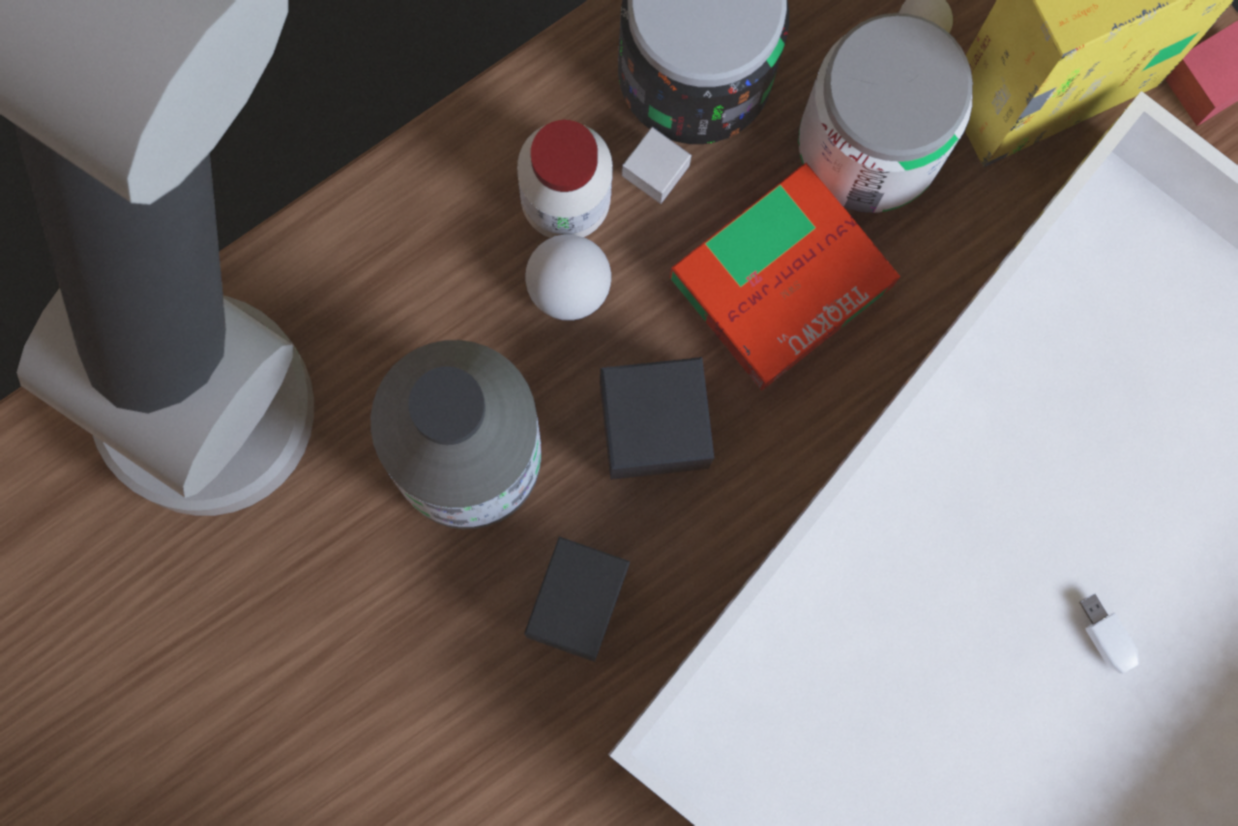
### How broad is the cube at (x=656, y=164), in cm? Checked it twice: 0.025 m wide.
2.5 cm

